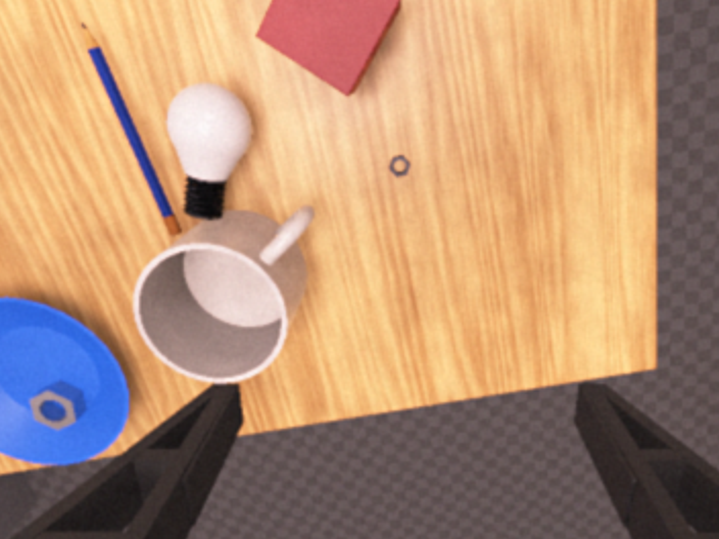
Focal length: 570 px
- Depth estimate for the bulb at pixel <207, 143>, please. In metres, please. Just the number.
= 0.355
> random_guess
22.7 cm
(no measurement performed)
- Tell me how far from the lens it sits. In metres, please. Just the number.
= 0.355
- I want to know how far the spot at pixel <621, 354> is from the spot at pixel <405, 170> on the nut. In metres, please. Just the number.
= 0.224
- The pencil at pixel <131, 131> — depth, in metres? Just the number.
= 0.397
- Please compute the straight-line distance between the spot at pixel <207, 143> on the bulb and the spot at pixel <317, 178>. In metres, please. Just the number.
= 0.08
